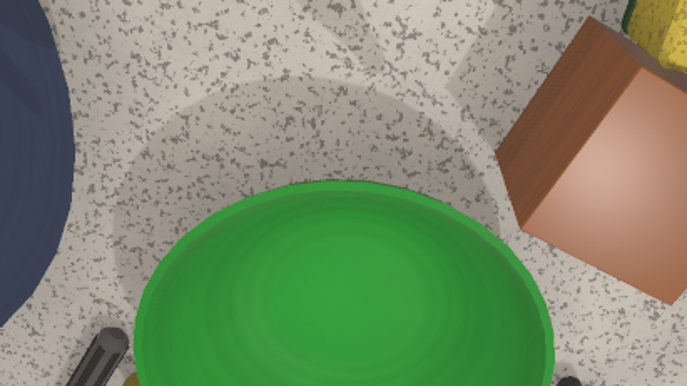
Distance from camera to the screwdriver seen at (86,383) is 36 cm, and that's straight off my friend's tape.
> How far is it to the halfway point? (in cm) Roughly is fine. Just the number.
18
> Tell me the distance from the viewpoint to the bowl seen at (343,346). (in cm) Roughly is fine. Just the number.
36
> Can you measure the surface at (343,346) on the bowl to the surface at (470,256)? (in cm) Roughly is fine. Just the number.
8
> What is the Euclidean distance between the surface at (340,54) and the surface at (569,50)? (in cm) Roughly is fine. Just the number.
9
